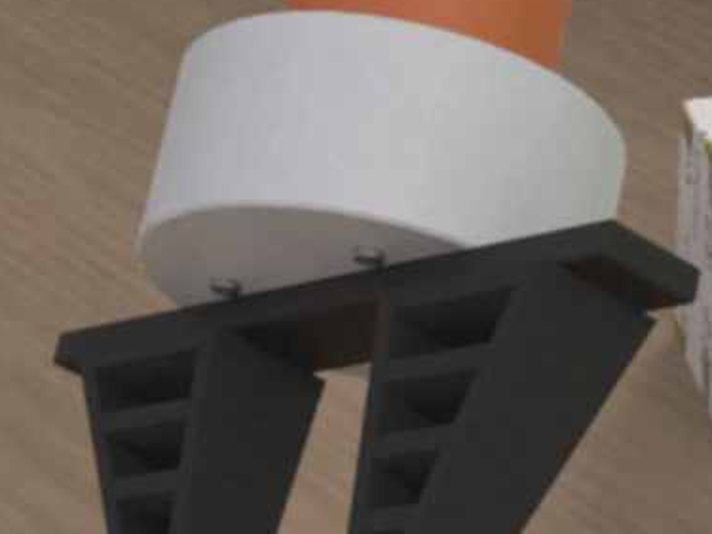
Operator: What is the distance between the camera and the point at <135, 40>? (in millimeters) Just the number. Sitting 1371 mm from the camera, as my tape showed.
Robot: 1371
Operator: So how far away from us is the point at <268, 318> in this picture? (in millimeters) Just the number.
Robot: 670
